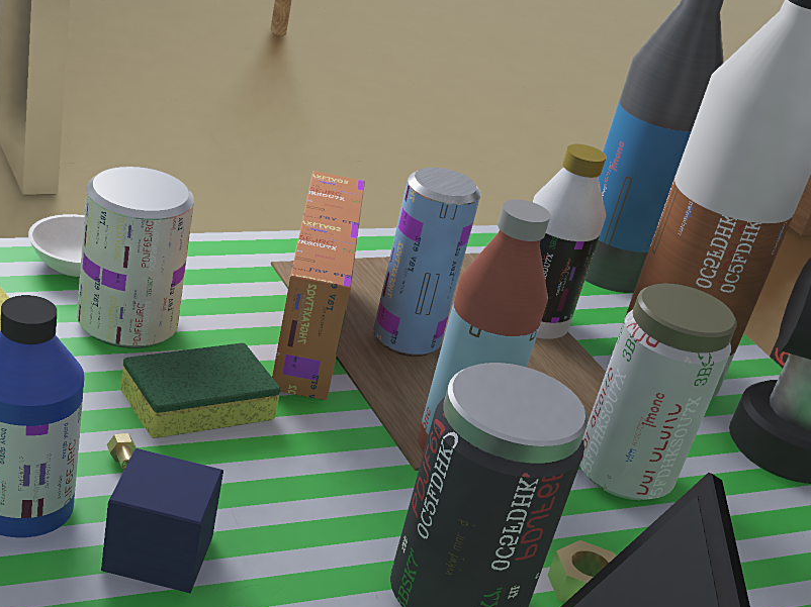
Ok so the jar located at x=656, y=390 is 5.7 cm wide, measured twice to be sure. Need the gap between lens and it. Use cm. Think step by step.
Actual size = 5.7 cm (from the question)
Edges: (605, 374), (706, 410)
Apparent size = √((706 − 605)² + (410 − 374)²) = 107 px
Focal length ≈ 1340 px
Distance = focal length × actual size ÷ apparent size = 1340 × 5.7 ÷ 107 = 71.4 cm
